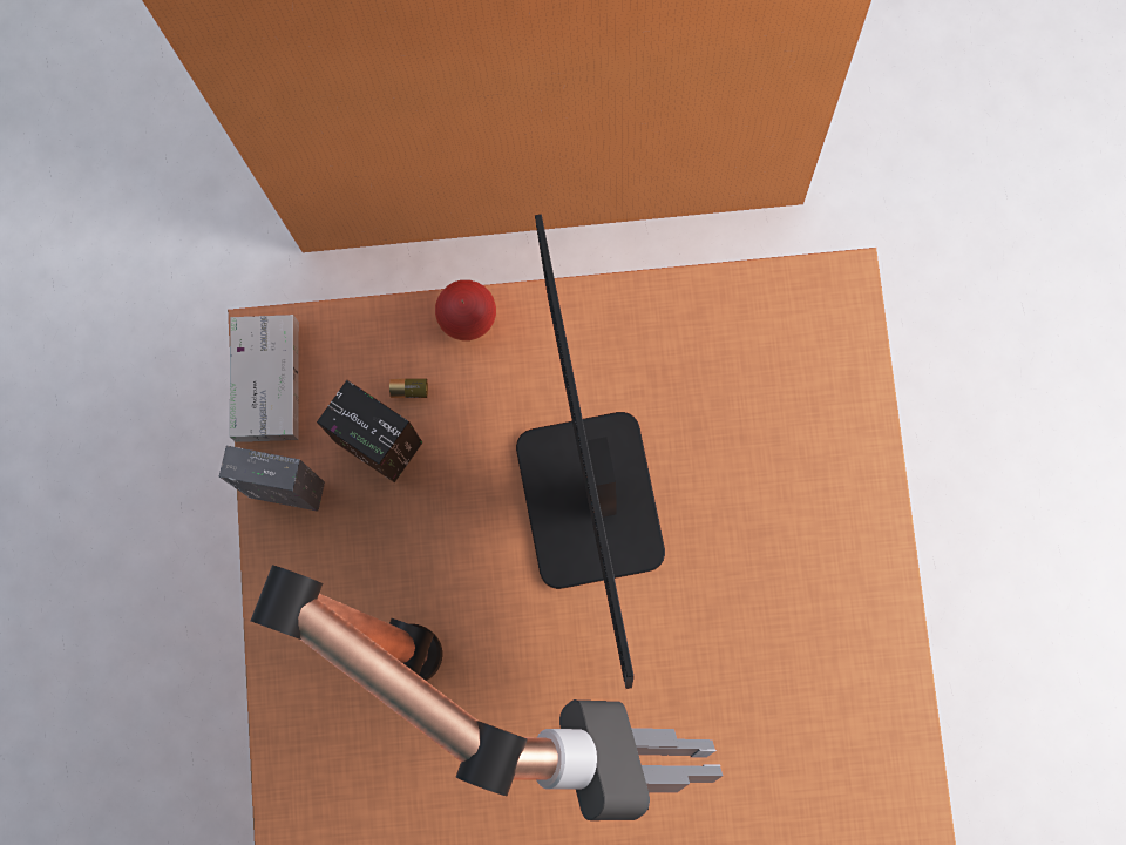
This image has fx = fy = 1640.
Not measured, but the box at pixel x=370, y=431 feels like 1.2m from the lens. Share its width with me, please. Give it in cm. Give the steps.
Depth ≈ 208.3 cm
Endpoints: (354, 454), (386, 406)
Size in the image = √((386 − 354)² + (454 − 406)²) = 58 px
Physical size = depth × size in the image ÷ focal length = 208.3 × 58 ÷ 1640 = 7.4 cm
